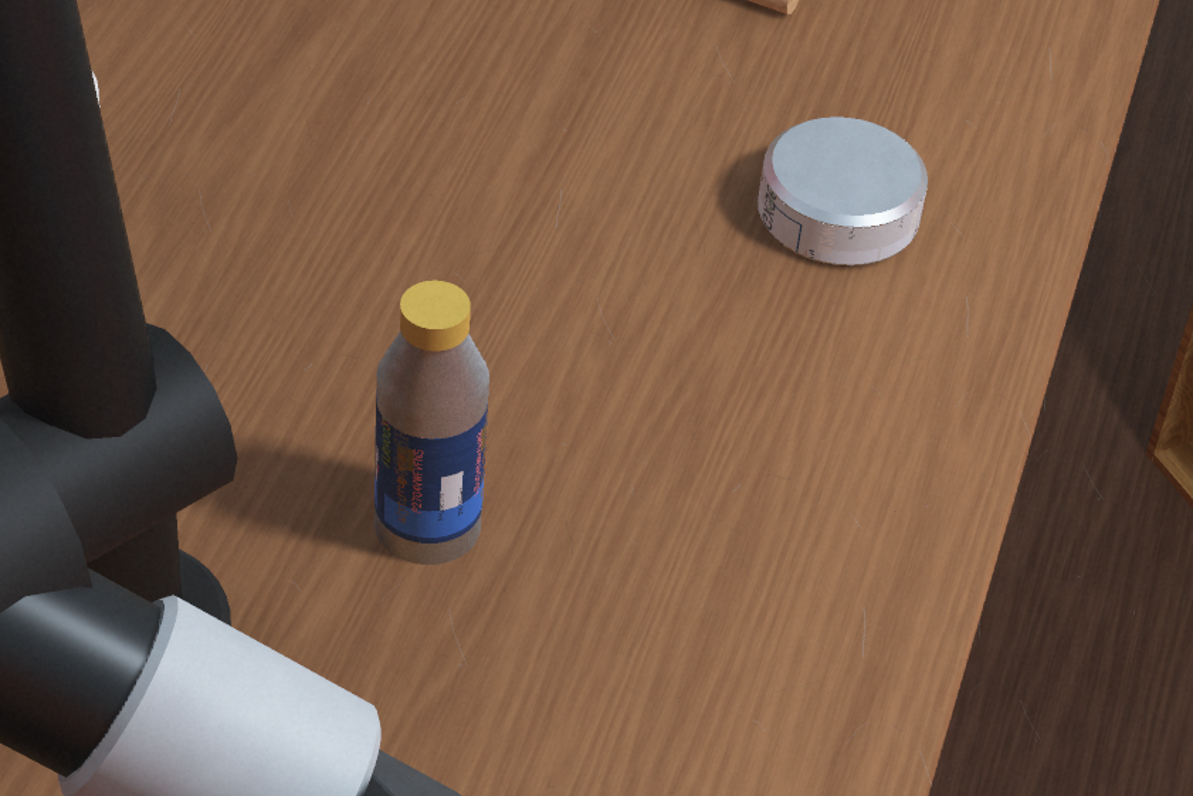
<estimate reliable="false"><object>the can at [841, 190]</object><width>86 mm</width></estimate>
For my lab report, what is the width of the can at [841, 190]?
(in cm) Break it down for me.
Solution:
Depth ≈ 137.9 cm
Edges: (762, 178), (923, 205)
Size in pixels = √((923 − 762)² + (205 − 178)²) = 163 px
Focal length ≈ 2690 px
Real size = depth × size in pixels / focal length = 137.9 × 163 / 2690 = 8.4 cm
